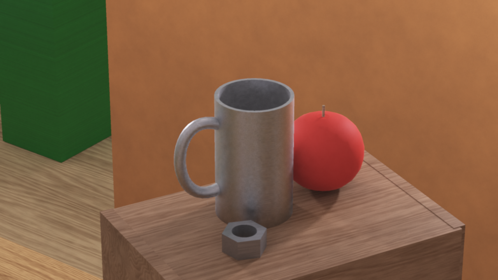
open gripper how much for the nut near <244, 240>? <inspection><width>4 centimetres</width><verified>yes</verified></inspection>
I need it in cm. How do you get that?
Real span ≈ 4.0 cm (your figure)
So the width is 4.0 cm.
